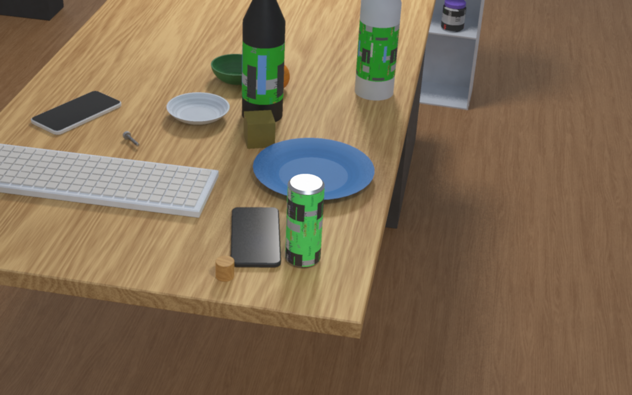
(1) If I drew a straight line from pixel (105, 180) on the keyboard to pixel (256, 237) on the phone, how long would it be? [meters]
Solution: The direct distance between pixel (105, 180) on the keyboard and pixel (256, 237) on the phone works out to 0.28m.
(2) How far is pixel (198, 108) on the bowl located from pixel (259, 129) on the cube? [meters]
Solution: The vector from pixel (198, 108) on the bowl to pixel (259, 129) on the cube has a length of 0.18m.
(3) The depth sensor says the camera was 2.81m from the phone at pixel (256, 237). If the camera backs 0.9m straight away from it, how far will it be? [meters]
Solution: That would be 3.71m.
